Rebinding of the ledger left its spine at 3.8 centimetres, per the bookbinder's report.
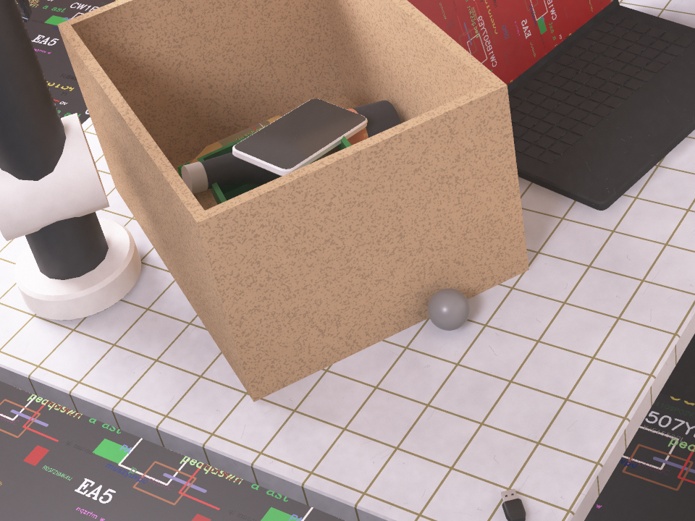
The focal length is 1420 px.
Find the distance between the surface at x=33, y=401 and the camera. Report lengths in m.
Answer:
2.504 metres
